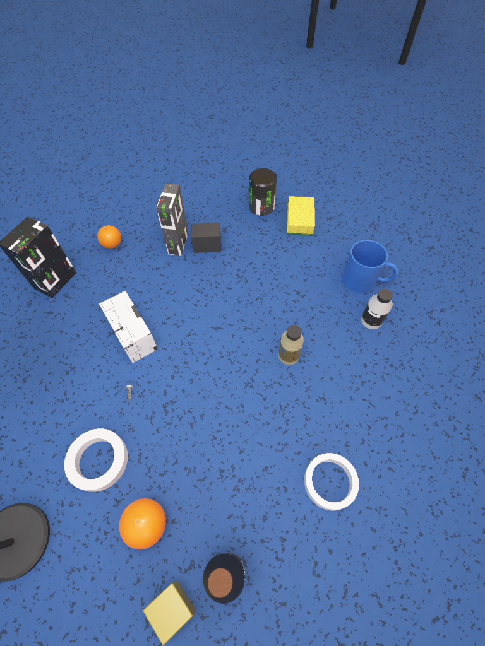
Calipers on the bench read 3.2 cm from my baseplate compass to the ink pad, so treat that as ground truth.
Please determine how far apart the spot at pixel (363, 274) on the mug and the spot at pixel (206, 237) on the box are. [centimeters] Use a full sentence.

A string stretched from the spot at pixel (363, 274) on the mug to the spot at pixel (206, 237) on the box would measure 40.1 cm.

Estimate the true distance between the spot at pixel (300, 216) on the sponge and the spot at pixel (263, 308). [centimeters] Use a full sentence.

Taking depth into account, the spot at pixel (300, 216) on the sponge and the spot at pixel (263, 308) are 29.9 cm apart.

